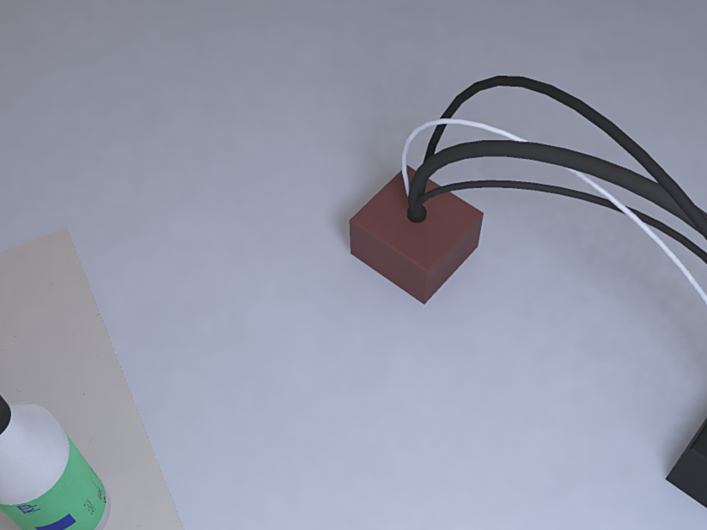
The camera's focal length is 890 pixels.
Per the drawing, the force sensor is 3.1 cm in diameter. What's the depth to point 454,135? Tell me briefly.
Depth: 90.6 cm.
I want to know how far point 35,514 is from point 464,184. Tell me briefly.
Looks like 39.1 cm.
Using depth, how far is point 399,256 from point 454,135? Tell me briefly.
About 19.9 cm.
